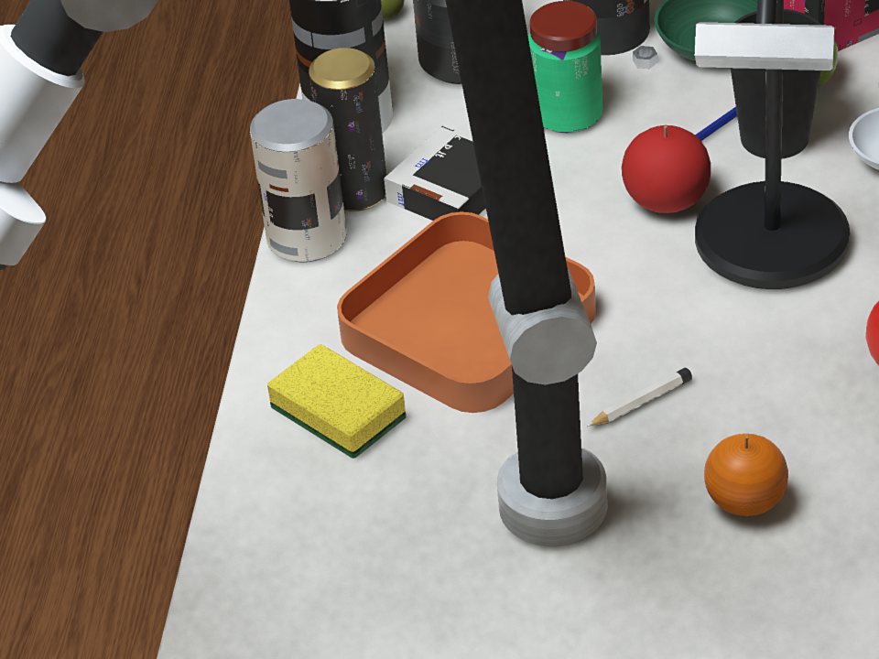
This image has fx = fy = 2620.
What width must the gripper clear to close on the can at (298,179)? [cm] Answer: 6 cm
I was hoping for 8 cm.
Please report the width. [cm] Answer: 6 cm
